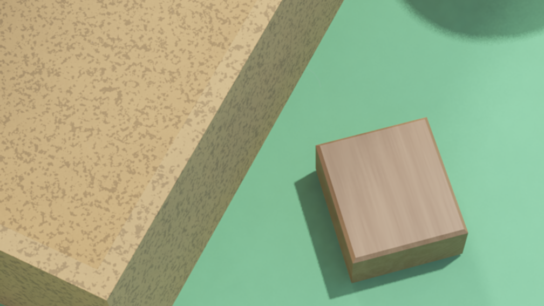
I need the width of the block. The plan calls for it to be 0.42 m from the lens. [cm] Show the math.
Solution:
Distance from the camera ≈ 48.3 cm
Endpoints: (330, 217), (449, 180)
Apparent span = sqrt((449 - 330)^2 + (217 - 180)^2) = 125 px
Focal length ≈ 1280 px
Actual span = distance from the camera * apparent span / focal length = 48.3 * 125 / 1280 = 4.7 cm
